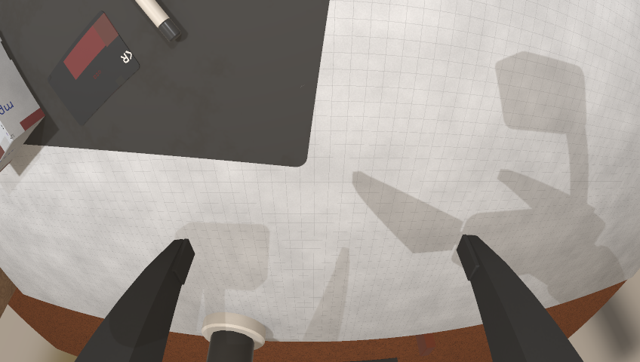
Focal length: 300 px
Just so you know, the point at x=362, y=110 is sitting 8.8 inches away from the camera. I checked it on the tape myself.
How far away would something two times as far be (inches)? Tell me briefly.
Going by the figure you gave, it's 17.6 inches.
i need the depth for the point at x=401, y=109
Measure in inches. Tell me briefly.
8.8 inches.
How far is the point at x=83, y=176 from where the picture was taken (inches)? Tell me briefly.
9.8 inches.
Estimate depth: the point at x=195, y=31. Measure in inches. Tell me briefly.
Depth: 7.2 inches.
